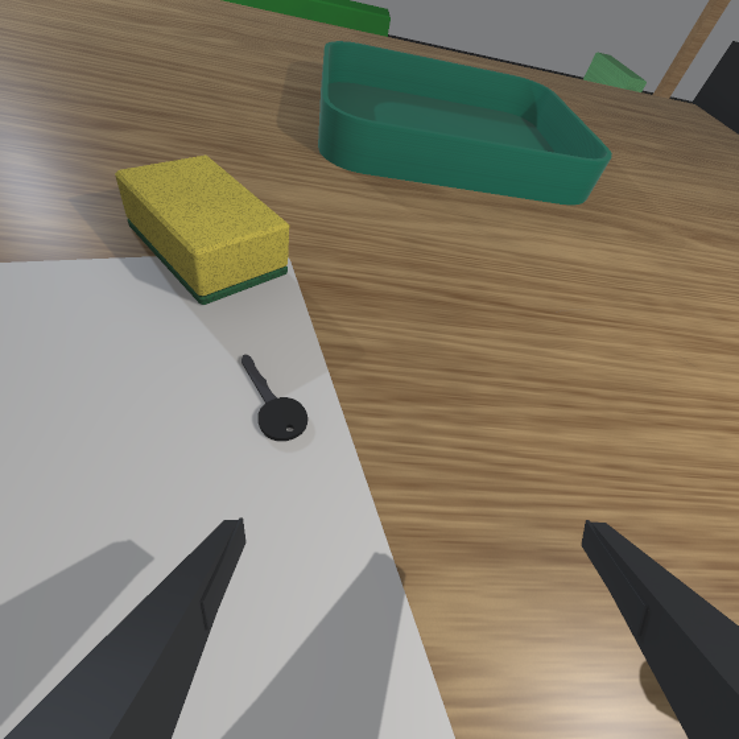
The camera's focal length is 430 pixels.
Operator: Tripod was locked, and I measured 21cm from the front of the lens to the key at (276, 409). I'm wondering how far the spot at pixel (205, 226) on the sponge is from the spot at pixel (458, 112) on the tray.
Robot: 45.1cm.
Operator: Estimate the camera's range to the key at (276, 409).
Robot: 21cm.
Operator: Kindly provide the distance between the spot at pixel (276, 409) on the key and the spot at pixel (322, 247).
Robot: 14.9cm.
